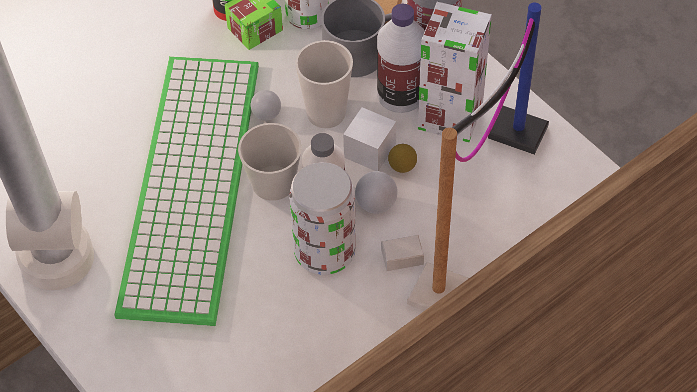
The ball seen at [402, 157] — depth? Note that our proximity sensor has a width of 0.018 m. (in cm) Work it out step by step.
True span ~ 3.8 cm
Opposite edges: (388, 158), (416, 158)
Span in the image = 416 - 388 = 28 px
Focal length ~ 1450 px
Depth = focal length * true span / span in the image = 1450 * 3.8 / 28 = 196.8 cm
